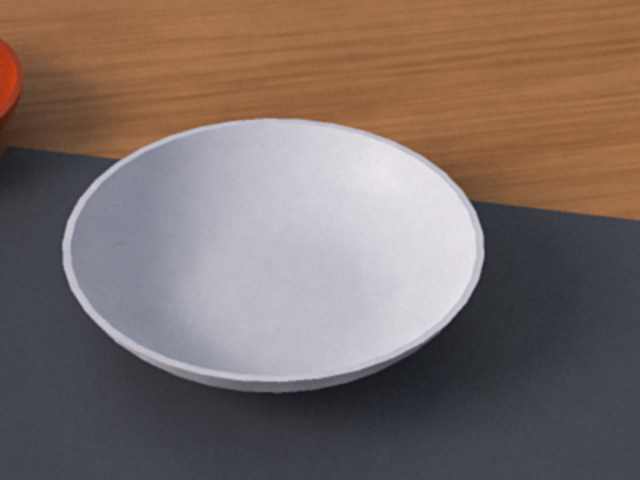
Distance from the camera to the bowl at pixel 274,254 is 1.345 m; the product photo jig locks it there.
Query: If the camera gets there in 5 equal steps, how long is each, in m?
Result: 0.269
